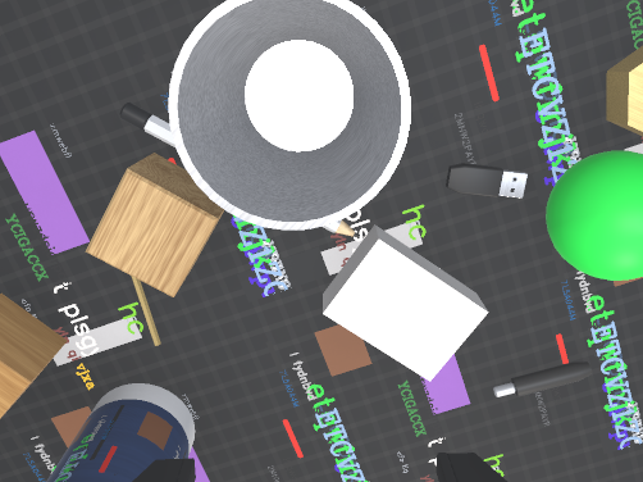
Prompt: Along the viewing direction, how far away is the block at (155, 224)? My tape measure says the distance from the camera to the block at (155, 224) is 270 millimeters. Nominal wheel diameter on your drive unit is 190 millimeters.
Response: 270 millimeters

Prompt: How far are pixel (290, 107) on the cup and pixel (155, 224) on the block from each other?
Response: 90 millimeters

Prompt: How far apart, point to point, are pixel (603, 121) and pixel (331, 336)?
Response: 189 millimeters

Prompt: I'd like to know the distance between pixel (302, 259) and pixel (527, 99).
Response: 146 millimeters

